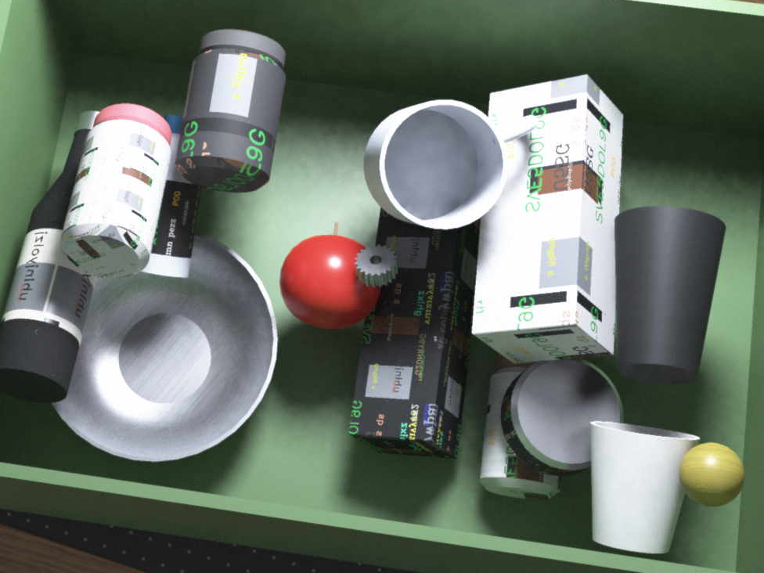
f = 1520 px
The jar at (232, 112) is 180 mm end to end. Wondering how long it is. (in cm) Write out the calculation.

True size = 18.0 cm, as given
No estimate is needed, so the answer is 18.0 cm.
